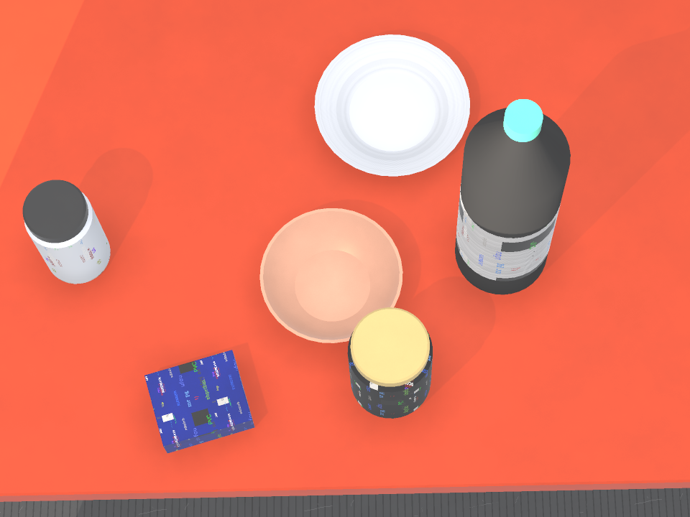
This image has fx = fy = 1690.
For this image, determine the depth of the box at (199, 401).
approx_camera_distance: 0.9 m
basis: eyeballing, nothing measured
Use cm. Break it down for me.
Real size ≈ 8.2 cm
Edge pixels: (154, 414), (243, 388)
Size in the image = √((243 − 154)² + (414 − 388)²) = 93 px
Depth = focal length × real size ÷ size in the image = 1690 × 8.2 ÷ 93 = 149.0 cm
